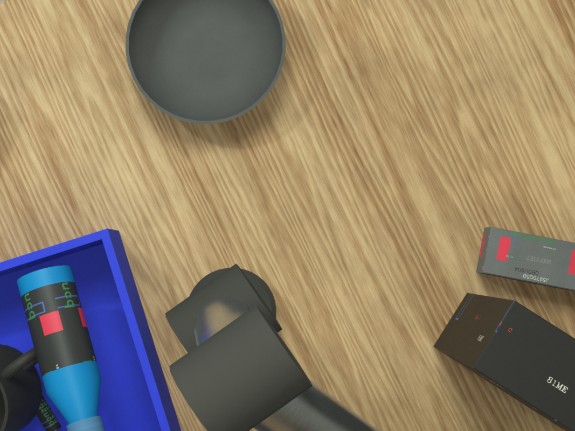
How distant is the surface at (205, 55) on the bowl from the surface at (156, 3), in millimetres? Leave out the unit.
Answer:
67
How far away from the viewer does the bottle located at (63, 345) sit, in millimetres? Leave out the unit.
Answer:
978
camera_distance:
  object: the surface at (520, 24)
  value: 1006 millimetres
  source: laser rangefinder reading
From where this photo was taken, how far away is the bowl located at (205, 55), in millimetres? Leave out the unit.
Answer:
999
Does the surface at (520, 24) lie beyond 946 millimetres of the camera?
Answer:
Yes
